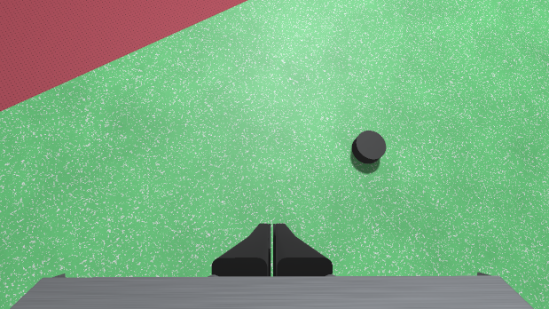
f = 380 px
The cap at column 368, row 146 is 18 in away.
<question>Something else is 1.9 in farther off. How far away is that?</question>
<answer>That would be 19.9 in.</answer>
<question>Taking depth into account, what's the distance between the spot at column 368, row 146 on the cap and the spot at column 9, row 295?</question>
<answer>Straight line: 16 in.</answer>
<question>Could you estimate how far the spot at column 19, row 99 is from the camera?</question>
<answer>The depth is 58.3 in.</answer>
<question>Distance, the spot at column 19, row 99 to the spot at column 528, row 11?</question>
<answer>65.4 in</answer>
